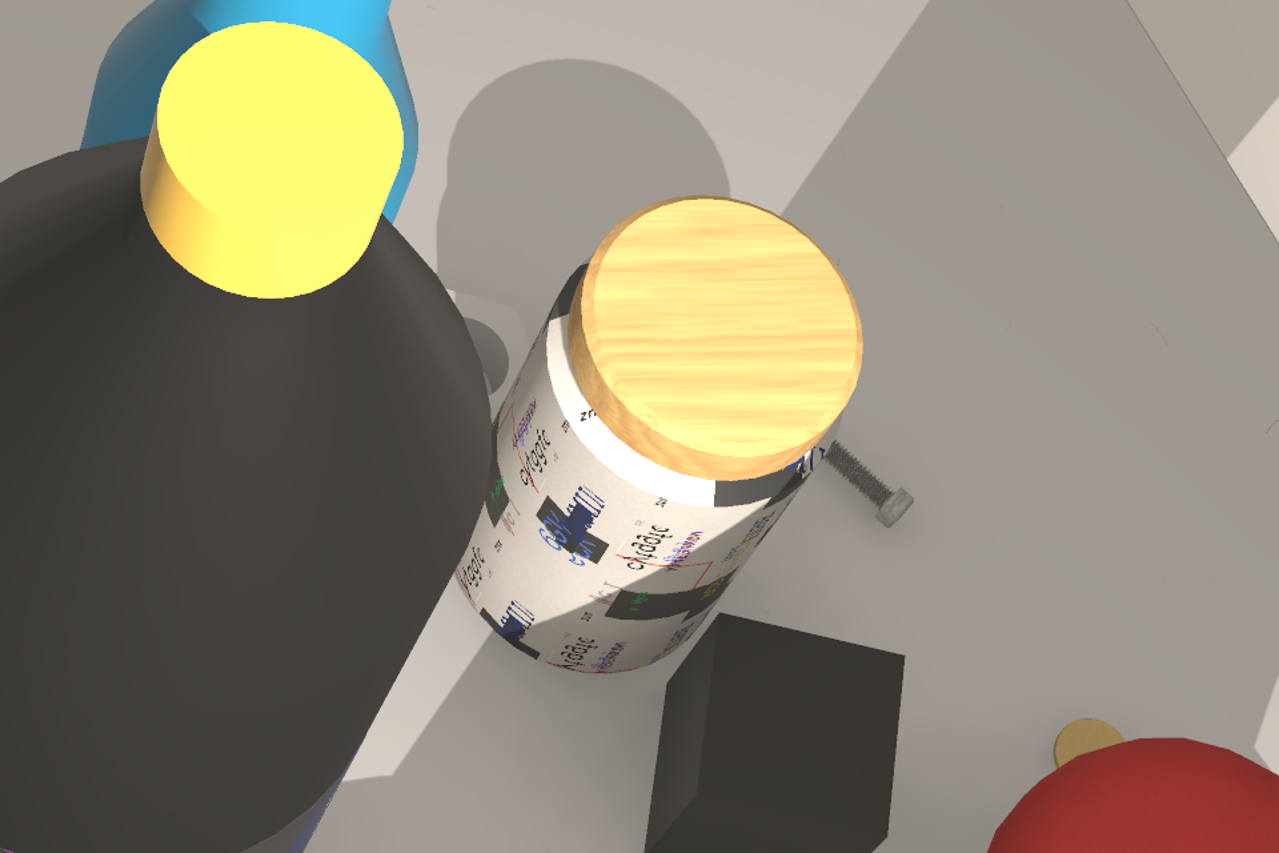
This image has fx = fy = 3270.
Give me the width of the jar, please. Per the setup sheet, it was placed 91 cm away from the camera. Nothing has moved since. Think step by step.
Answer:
Depth ≈ 91.0 cm (as stated)
Edges: (524, 361), (784, 510)
Apparent size = sqrt((784 - 524)^2 + (510 - 361)^2) = 300 px
Real size = depth * apparent size / focal length = 91.0 * 300 / 3270 = 8.3 cm
